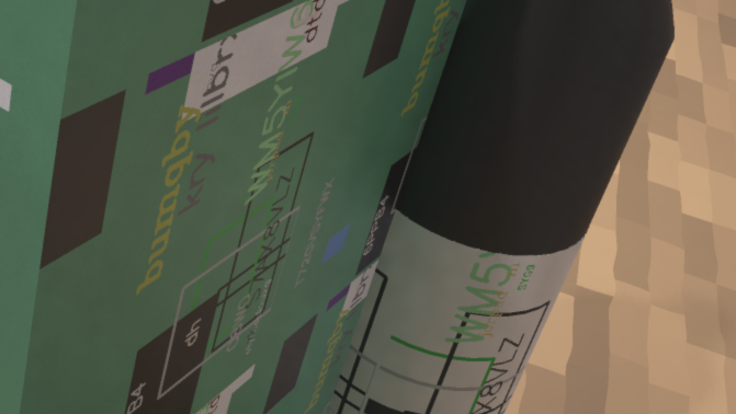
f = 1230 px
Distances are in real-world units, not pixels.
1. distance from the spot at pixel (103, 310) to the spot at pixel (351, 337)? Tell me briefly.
7.7 inches
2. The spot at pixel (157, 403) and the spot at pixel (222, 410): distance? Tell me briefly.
About 1.9 inches, straight-line.
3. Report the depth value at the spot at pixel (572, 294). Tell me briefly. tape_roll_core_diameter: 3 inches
Around 27.3 inches.
